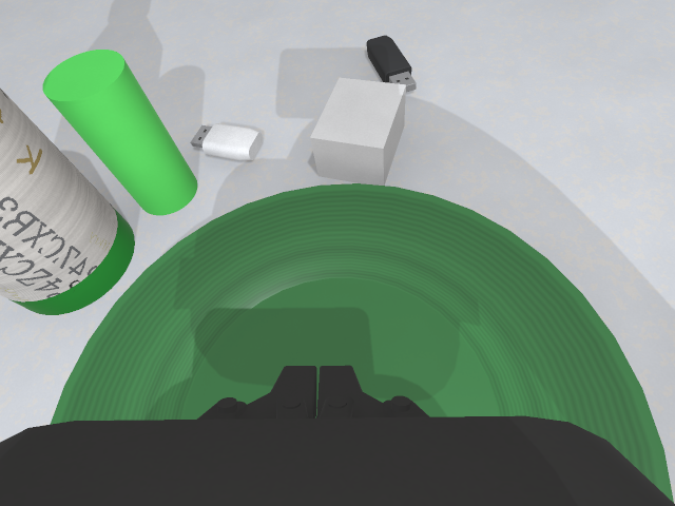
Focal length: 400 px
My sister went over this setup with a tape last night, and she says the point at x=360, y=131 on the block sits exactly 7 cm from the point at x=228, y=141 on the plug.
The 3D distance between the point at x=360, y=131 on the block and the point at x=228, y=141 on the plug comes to 7 cm.
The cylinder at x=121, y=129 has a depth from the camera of 15 cm.
